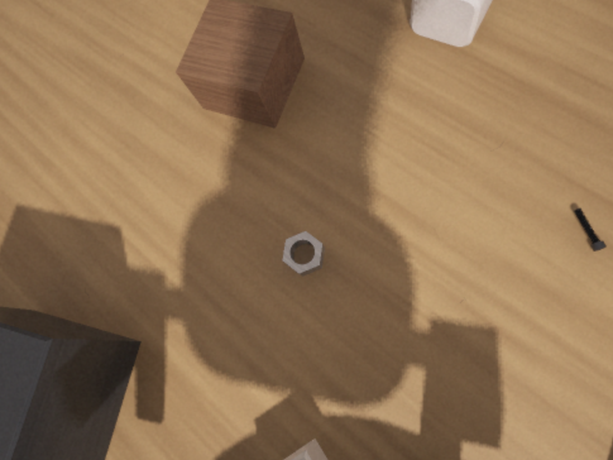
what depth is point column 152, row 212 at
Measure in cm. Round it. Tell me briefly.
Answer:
It's about 22 cm away.
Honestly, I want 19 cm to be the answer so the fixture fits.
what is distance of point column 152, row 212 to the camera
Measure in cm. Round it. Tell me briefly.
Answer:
Roughly 22 cm.
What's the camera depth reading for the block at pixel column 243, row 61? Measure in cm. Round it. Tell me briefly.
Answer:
It's about 19 cm away.
